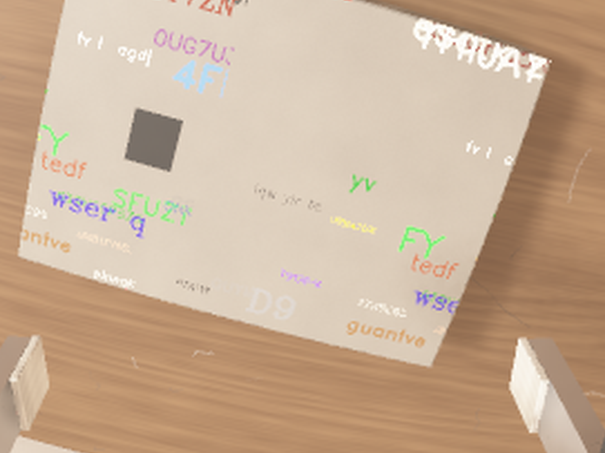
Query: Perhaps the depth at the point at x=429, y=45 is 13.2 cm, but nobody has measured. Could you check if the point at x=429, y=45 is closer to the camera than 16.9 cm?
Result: no
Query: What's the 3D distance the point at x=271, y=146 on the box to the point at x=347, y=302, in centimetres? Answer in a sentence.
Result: My estimate is 6.1 cm.
